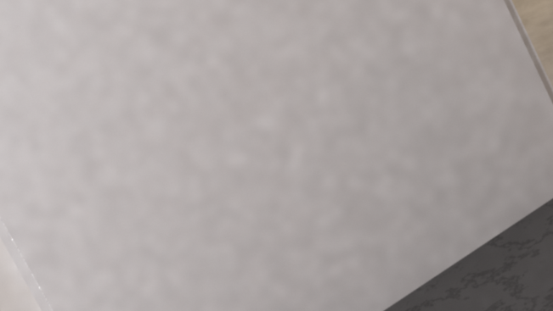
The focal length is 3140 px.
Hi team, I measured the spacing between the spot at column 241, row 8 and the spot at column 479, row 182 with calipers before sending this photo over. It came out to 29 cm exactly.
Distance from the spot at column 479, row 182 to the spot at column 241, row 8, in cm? 29 cm.
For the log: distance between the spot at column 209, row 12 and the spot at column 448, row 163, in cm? ~28 cm.
